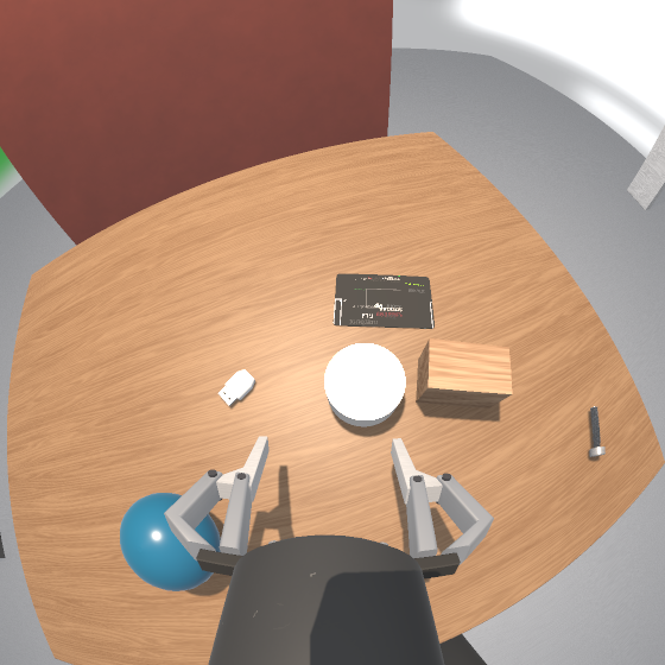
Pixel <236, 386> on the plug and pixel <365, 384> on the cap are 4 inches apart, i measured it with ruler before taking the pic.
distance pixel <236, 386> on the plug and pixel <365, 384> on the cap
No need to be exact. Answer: 4 inches.
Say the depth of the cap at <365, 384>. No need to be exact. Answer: 8 inches.
